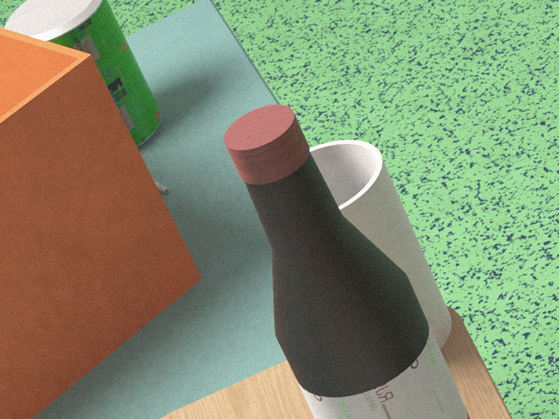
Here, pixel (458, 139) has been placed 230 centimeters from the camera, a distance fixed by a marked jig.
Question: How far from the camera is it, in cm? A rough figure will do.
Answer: 230 centimeters

